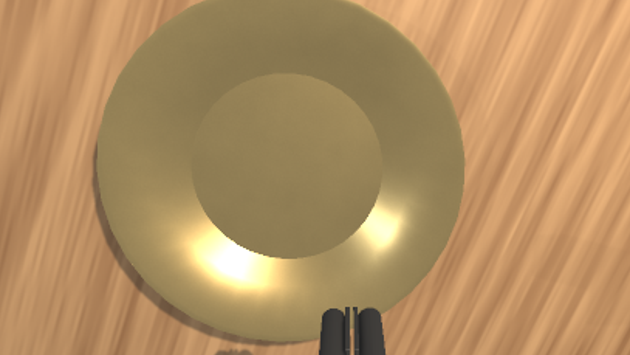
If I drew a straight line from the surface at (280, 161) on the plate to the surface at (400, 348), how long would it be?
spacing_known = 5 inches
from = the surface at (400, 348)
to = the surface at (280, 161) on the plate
5 inches
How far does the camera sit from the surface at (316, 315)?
10 inches
